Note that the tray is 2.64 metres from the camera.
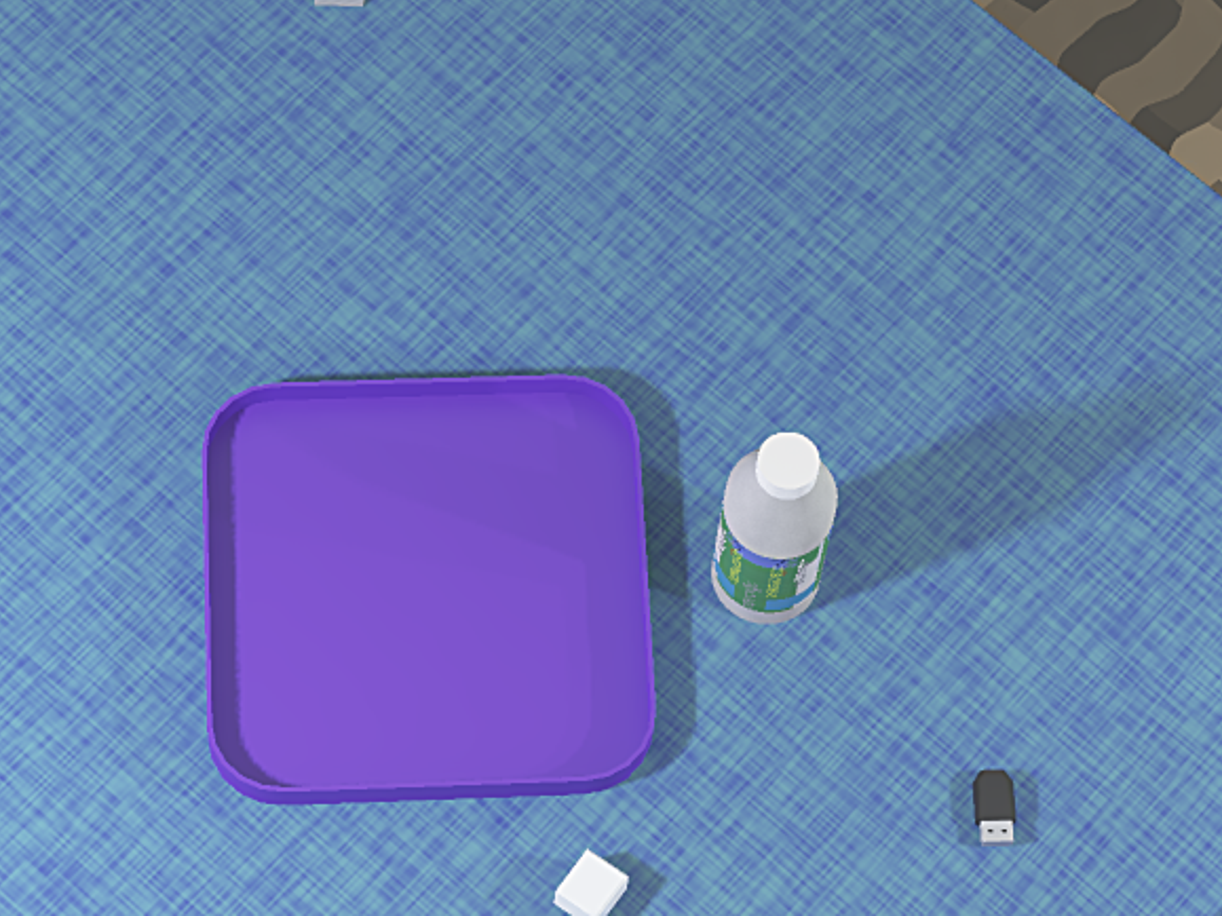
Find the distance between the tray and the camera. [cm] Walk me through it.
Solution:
Distance ≈ 264.0 cm (your figure)
So the depth is 264.0 cm.
